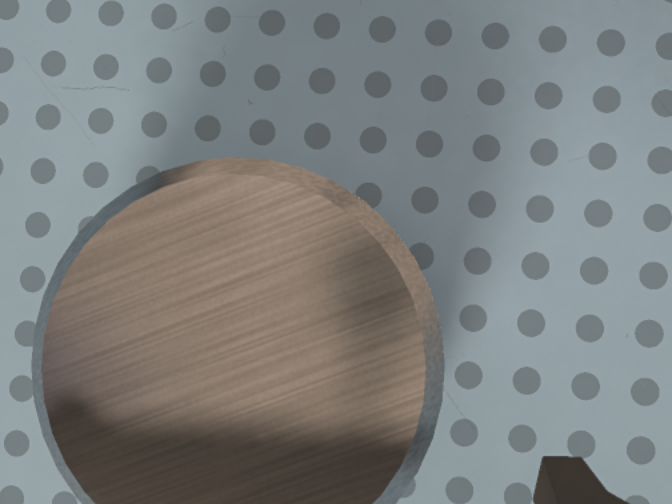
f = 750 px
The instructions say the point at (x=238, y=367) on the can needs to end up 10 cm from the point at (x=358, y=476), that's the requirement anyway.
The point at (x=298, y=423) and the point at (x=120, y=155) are 8.4 cm apart.
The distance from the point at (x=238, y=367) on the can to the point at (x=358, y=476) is 3.2 cm.
